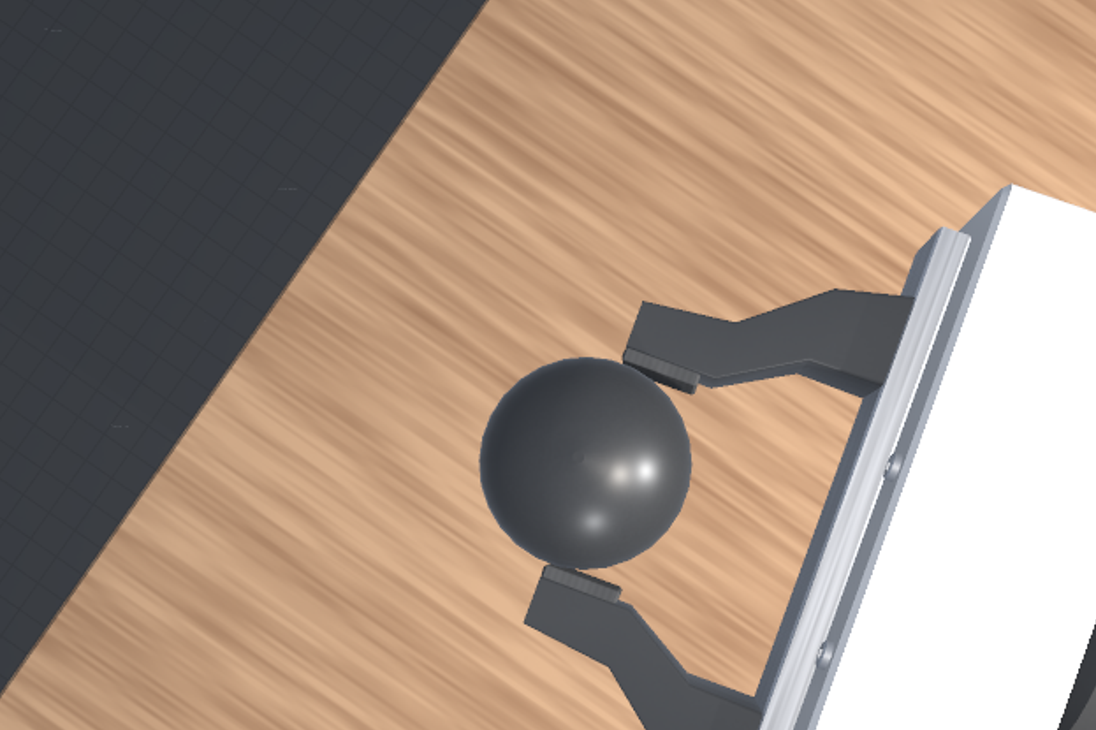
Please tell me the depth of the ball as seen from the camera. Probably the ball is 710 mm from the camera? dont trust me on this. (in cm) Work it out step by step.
Physical size: about 3.8 cm
Endpoints: (479, 463), (690, 463)
Size in the image = 690 - 479 = 211 px
Focal length: about 1160 px
Distance = focal length * physical size / size in the image = 1160 * 3.8 / 211 = 20.9 cm
